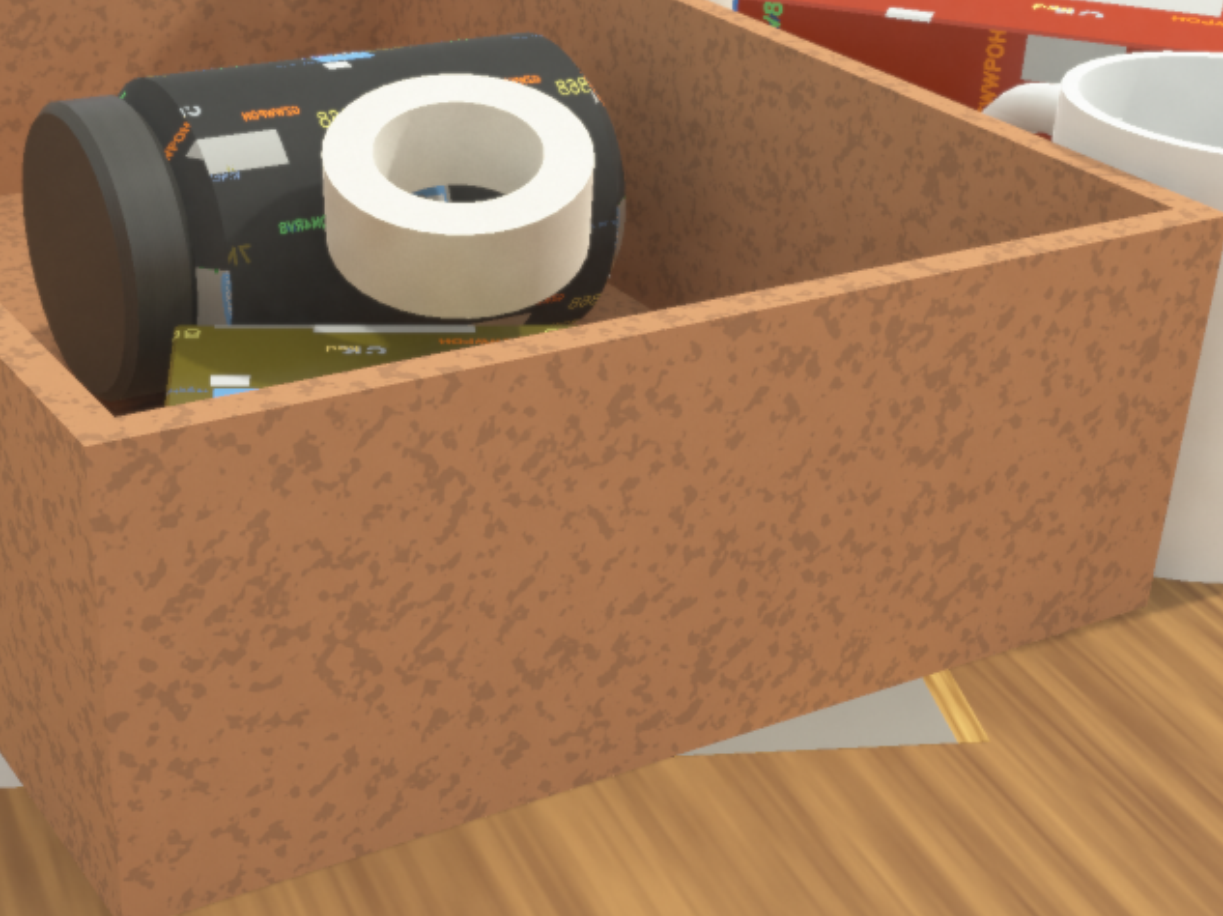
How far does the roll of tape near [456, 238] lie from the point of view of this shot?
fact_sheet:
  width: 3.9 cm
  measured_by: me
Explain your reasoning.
Actual size ≈ 3.9 cm (from the question)
Opposite edges: (325, 196), (590, 196)
Size in the image = 590 - 325 = 265 px
Focal length ≈ 2130 px
Distance from the camera = focal length · actual size / size in the image = 2130 · 3.9 / 265 = 31.3 cm
